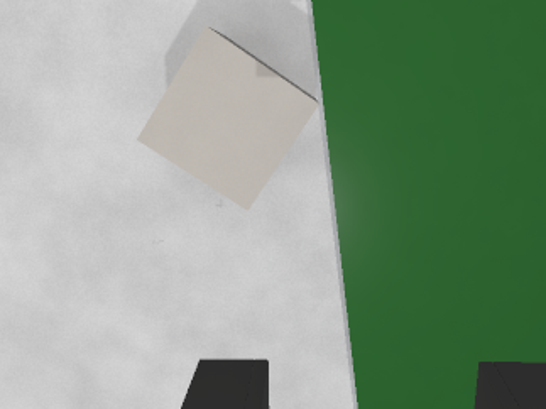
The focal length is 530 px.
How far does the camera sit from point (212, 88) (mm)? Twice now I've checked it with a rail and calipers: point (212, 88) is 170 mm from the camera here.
170 mm
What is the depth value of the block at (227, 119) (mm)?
approx. 172 mm
